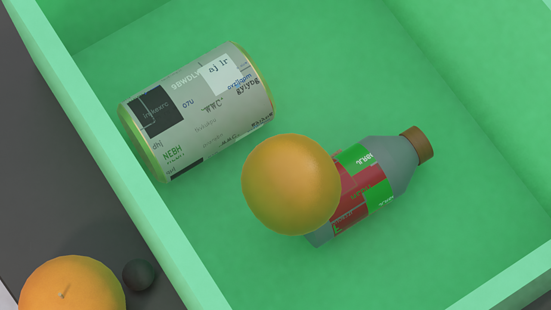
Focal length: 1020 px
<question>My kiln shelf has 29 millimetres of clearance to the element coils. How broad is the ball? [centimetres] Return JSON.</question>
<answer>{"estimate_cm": 2.5}</answer>
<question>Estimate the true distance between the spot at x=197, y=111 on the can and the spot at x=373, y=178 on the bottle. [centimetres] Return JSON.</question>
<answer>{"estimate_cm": 14.4}</answer>
